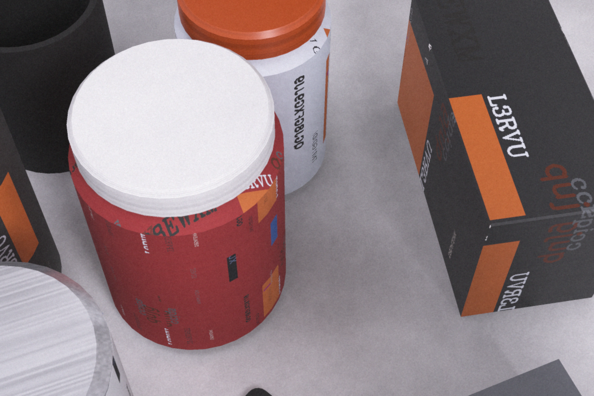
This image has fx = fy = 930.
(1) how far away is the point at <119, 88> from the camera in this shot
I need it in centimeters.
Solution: 32.6cm
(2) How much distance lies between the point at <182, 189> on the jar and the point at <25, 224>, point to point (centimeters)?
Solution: 8.9cm
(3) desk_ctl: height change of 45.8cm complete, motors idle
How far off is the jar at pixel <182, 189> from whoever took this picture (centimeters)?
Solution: 30.2cm
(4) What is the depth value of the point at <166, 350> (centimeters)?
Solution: 39.5cm
